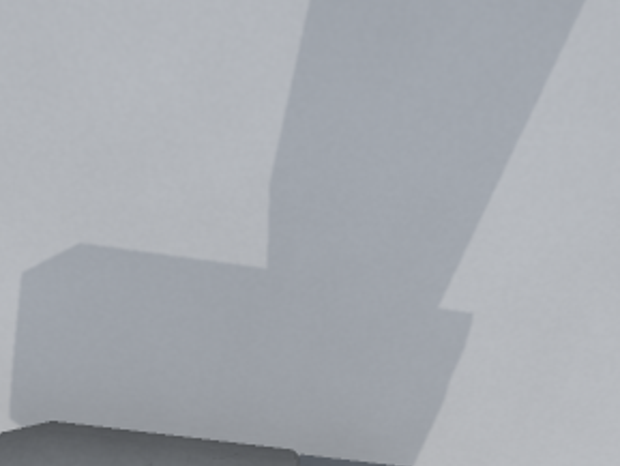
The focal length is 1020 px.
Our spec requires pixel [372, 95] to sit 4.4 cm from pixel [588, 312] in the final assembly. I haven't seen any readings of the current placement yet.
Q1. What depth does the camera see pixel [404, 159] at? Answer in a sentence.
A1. The range from the camera to pixel [404, 159] is 11.5 cm.

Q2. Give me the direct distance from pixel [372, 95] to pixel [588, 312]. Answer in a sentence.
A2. Between pixel [372, 95] and pixel [588, 312], the distance is 4 cm.

